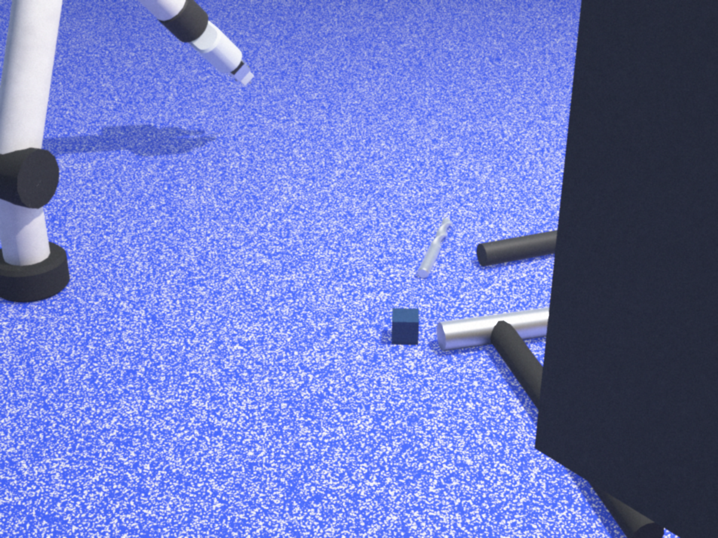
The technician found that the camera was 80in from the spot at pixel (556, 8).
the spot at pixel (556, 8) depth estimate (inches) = 80
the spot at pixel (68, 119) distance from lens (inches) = 58
